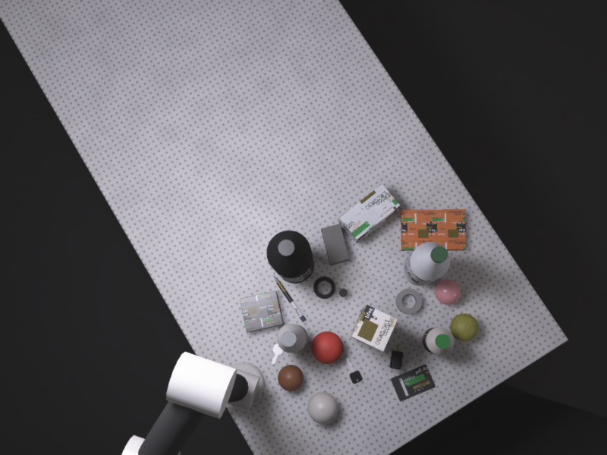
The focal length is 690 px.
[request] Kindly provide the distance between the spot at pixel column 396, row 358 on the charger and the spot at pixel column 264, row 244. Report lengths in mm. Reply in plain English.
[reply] I get 391 millimeters.
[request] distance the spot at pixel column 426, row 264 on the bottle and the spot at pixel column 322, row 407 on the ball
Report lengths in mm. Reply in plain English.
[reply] The distance is about 389 millimeters.
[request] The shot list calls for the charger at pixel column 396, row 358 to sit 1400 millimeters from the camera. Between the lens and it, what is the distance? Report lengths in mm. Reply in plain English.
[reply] It's roughly 1506 millimeters from the lens.
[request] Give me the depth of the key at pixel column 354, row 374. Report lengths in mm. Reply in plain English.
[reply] Close to 1536 millimeters.
